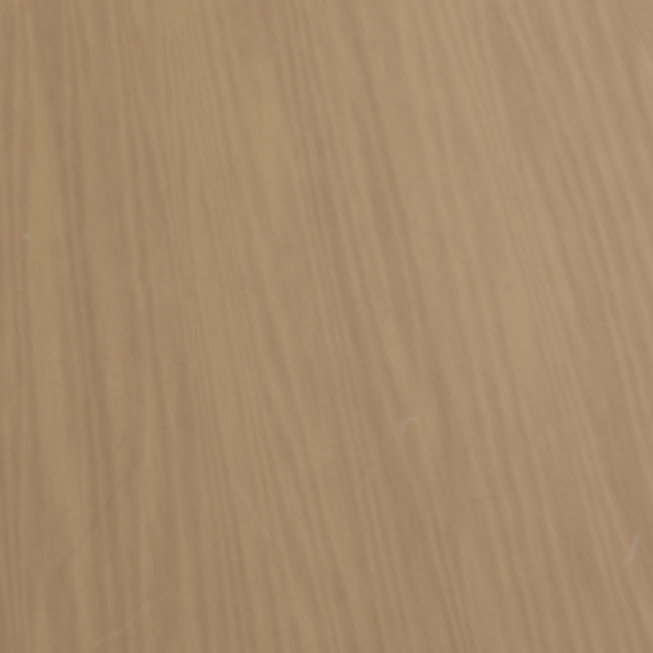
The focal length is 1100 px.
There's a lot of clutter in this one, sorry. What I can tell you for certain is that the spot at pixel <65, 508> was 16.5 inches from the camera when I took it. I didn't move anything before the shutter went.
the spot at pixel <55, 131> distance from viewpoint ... 19.1 inches
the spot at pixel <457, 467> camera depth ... 16.5 inches
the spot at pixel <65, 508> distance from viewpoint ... 16.5 inches
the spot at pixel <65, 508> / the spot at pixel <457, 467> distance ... 5.9 inches
